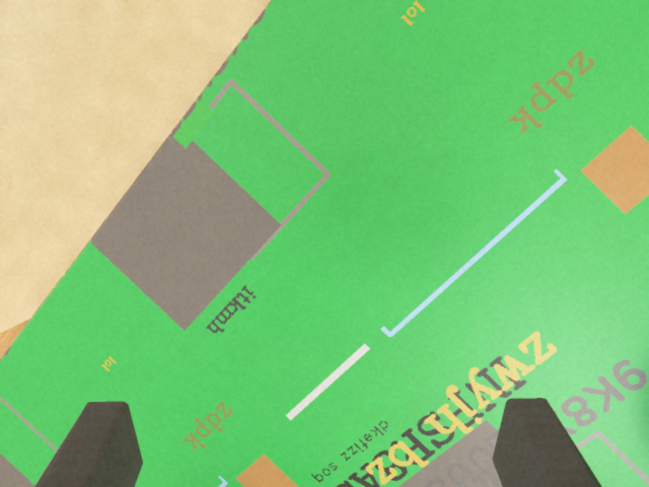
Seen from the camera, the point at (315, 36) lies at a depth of 0.173m.
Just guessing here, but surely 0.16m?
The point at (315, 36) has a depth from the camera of 0.173m.
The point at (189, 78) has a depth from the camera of 0.99m.
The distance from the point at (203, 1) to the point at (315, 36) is 0.755m.
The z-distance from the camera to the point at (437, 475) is 0.205m.
